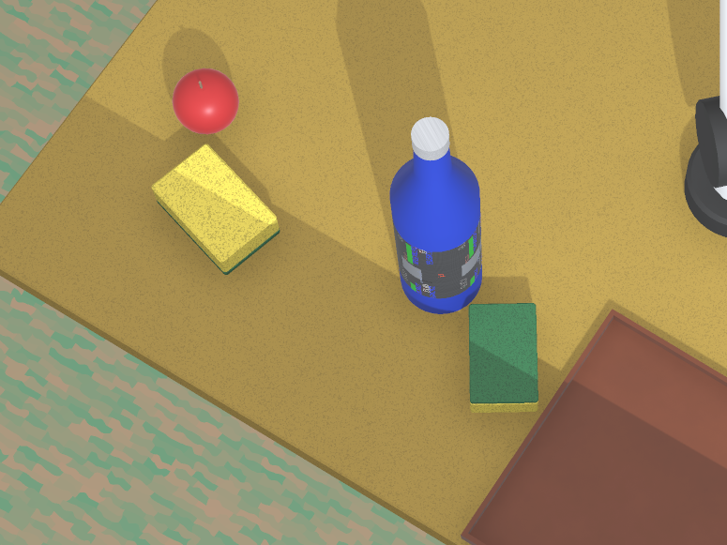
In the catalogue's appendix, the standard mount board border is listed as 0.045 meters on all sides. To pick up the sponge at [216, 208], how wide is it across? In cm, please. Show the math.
Depth ≈ 183.6 cm
Opposite edges: (187, 235), (243, 183)
Apparent size = √((243 - 187)² + (235 - 183)²) = 76 px
Focal length ≈ 1990 px
True size = depth × apparent size / focal length = 183.6 × 76 / 1990 = 7.0 cm
